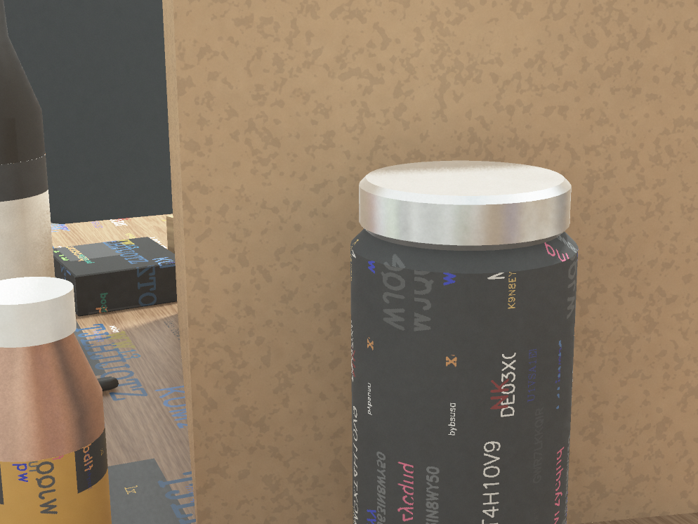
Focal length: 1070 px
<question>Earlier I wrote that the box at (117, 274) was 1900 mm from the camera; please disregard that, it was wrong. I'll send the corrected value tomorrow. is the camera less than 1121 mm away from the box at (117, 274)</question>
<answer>Yes</answer>
